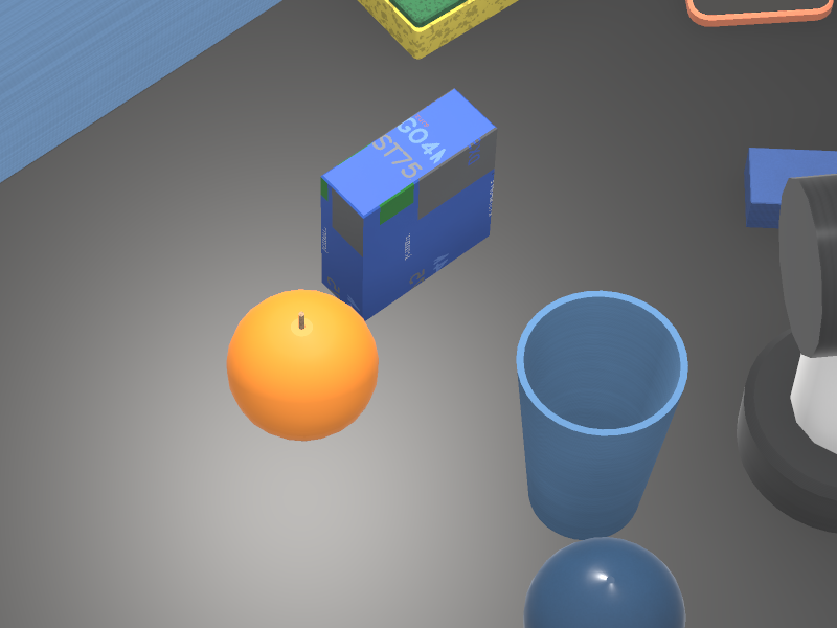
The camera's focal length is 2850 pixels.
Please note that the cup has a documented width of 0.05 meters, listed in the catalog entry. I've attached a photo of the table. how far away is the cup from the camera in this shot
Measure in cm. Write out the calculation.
True size = 5.0 cm (given)
Edges: (522, 421), (676, 407)
Size in the image = sqrt((676 - 522)^2 + (421 - 407)^2) = 155 px
Depth = focal length * true size / size in the image = 2850 * 5.0 / 155 = 91.9 cm
